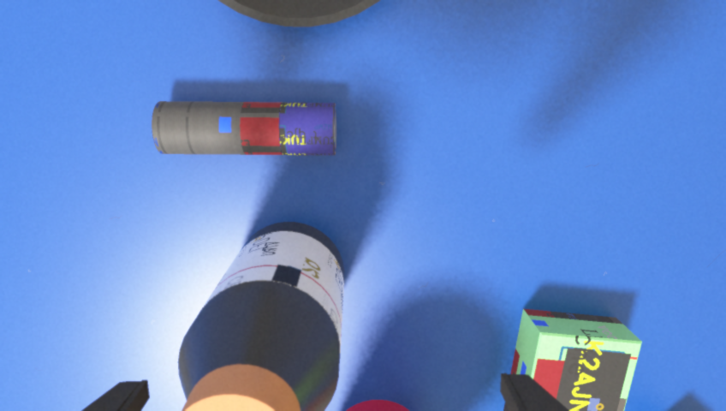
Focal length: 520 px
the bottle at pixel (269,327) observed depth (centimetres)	14
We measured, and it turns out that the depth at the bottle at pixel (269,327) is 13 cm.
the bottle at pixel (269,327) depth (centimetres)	13
